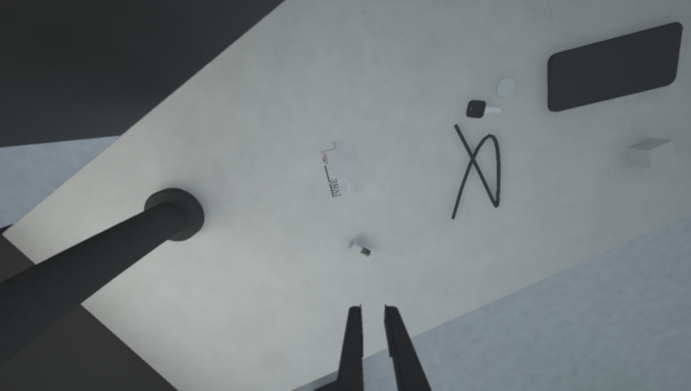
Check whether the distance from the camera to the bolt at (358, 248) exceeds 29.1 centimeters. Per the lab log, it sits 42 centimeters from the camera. Yes
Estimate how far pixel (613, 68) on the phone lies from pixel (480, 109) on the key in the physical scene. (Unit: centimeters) 17 centimeters
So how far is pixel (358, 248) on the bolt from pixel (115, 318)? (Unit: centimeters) 51.4 centimeters
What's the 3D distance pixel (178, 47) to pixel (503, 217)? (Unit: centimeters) 76.6 centimeters
